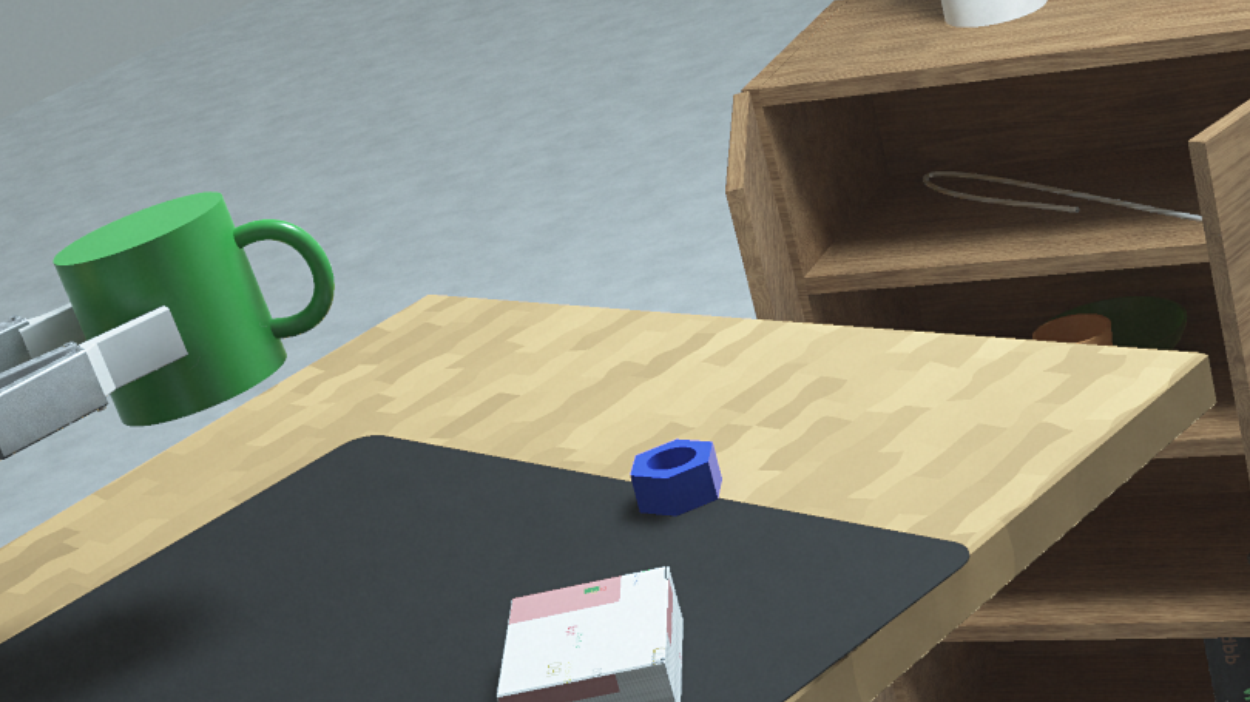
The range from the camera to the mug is 48.3 inches.
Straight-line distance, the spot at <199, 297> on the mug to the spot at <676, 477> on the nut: 9.3 inches.
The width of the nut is 1.6 inches.
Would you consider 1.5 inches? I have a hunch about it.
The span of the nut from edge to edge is 1.6 inches.
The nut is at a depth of 49.6 inches.
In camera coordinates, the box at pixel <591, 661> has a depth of 42.8 inches.
